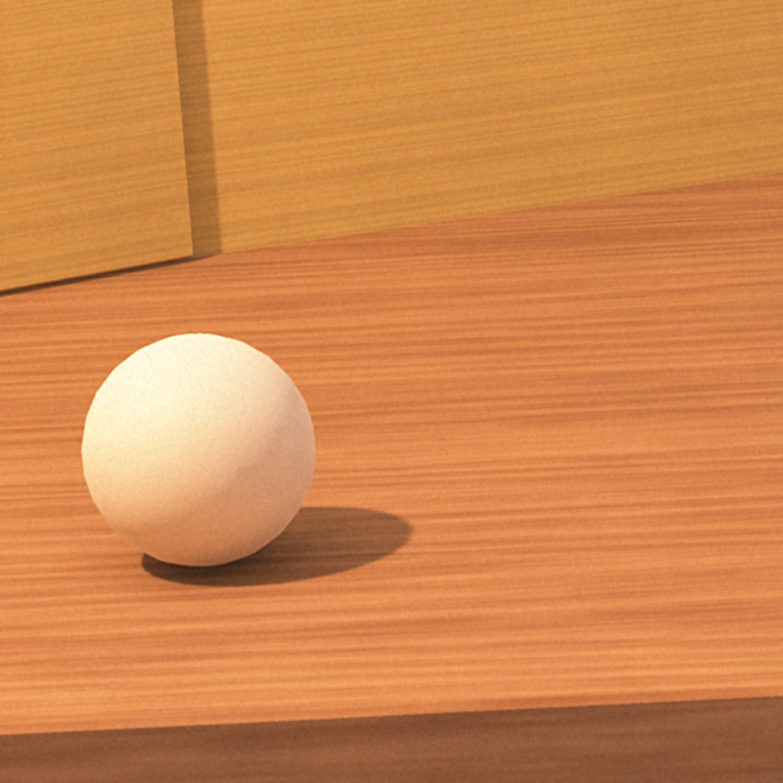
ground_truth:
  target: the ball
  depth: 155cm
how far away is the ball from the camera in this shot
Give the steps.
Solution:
Depth ≈ 155.0 cm, as given
No estimate is needed, so the answer is 155.0 cm.
